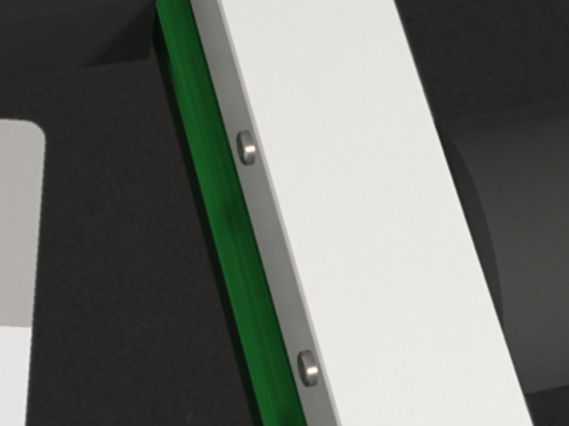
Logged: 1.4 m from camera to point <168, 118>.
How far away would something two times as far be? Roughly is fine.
That comes to 2.8 m.
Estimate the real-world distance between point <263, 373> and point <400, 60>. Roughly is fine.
I get 0.05 m.
